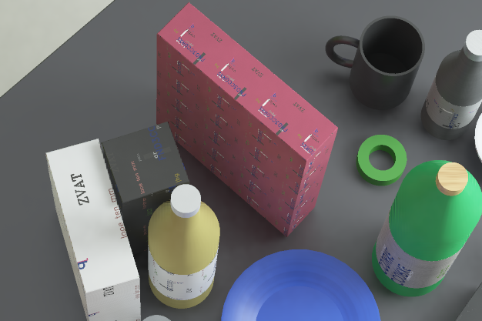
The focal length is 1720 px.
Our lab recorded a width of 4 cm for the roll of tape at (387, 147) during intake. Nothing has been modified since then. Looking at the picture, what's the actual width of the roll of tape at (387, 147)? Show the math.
True span ≈ 4.0 cm (given)
So the width is 4.0 cm.
